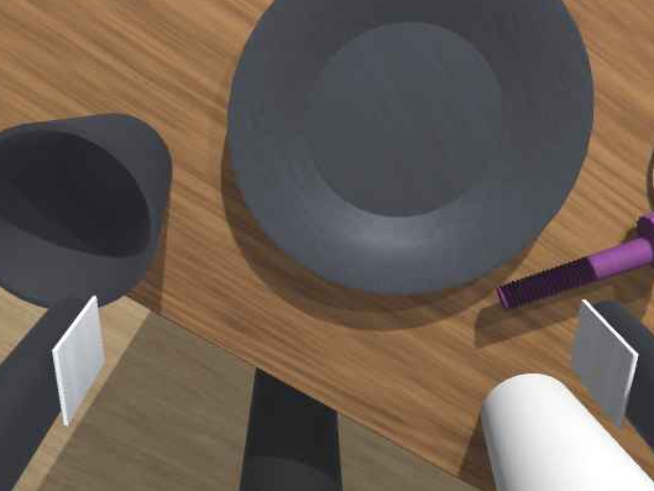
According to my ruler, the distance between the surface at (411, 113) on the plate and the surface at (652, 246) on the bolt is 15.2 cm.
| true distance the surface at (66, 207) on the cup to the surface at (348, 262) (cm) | 15.8 |
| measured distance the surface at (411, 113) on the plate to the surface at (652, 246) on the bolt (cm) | 15.2 |
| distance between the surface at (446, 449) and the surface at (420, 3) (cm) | 28.9 |
